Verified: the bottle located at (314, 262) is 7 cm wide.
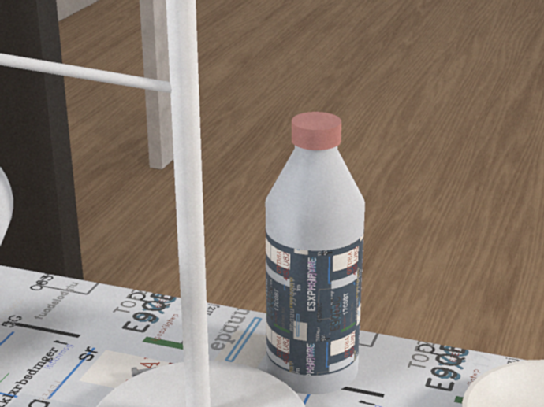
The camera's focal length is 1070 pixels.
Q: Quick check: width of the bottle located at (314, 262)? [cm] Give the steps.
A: Actual size = 7.0 cm (your figure)
So the width is 7.0 cm.
